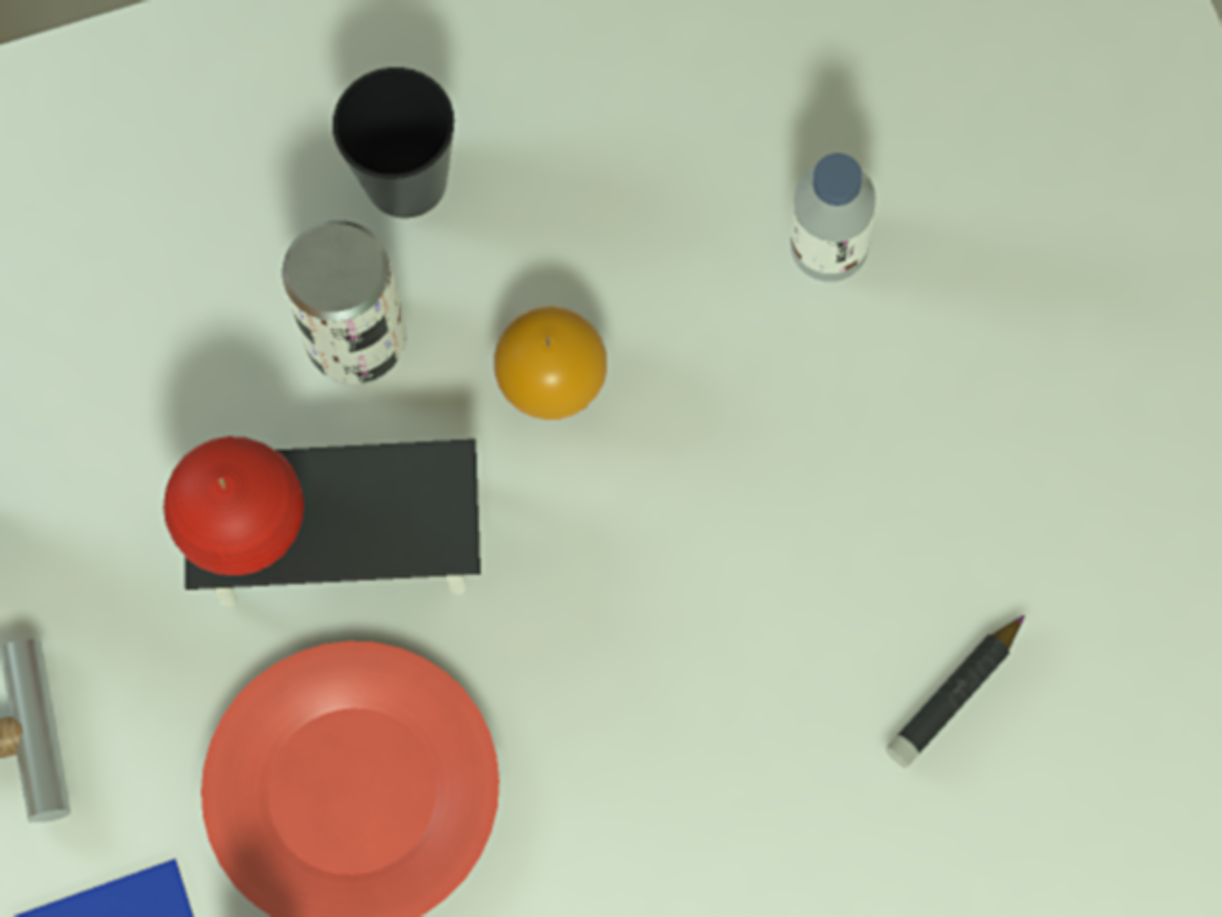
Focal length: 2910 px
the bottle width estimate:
0.05 meters
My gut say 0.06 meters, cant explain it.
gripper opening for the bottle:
0.05 meters
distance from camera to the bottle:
1.81 meters
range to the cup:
1.92 meters
